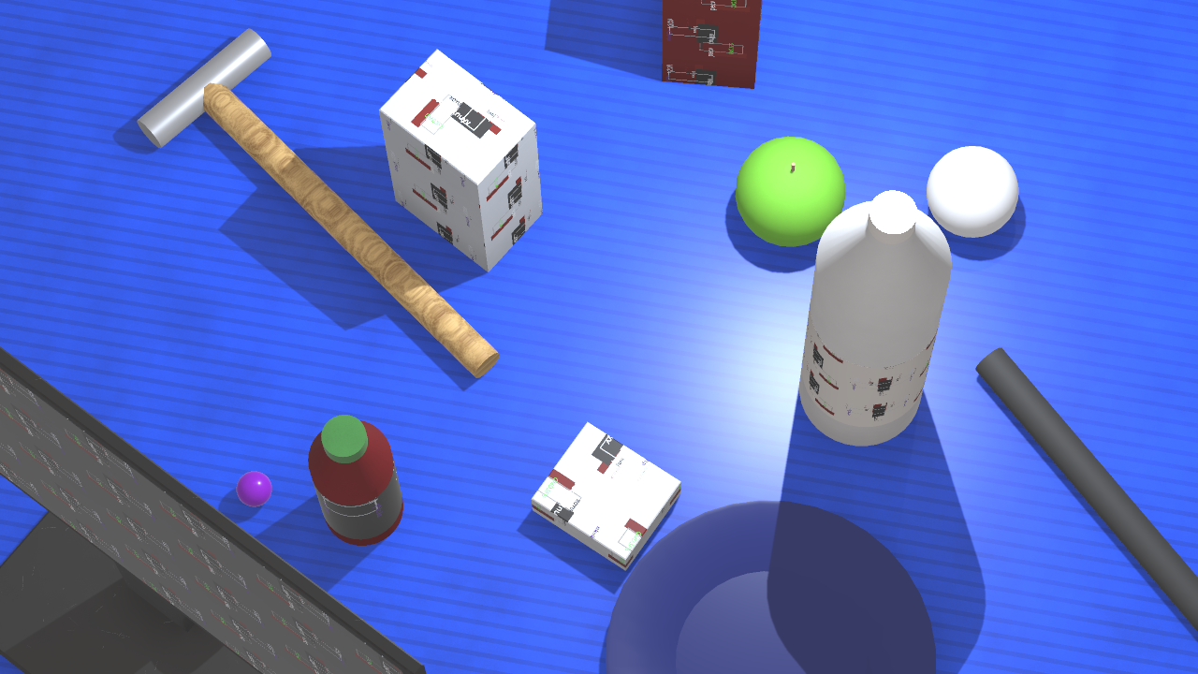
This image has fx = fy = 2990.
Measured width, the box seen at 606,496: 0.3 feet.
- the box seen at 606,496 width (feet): 0.3
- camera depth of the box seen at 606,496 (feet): 7.6
